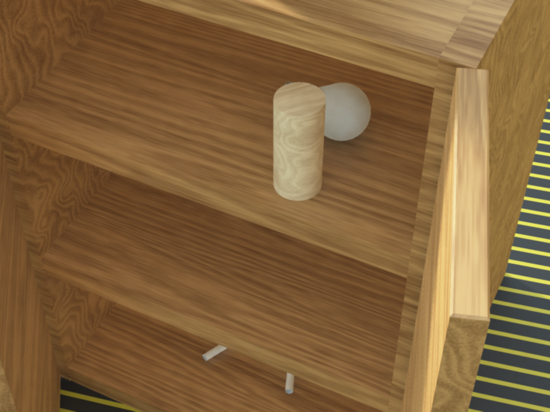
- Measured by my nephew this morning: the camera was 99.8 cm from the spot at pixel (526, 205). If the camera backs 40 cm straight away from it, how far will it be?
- 139.8 cm
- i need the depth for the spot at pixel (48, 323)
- 80.9 cm
